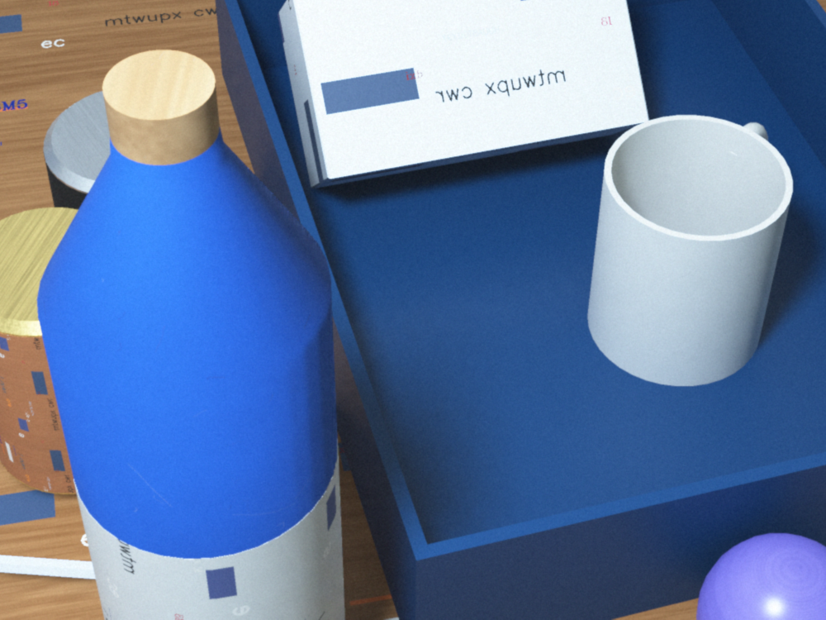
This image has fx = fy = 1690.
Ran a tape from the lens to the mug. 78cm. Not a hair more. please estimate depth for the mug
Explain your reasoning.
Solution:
Depth = 78.0 cm (your figure)
Answer: 78.0 cm
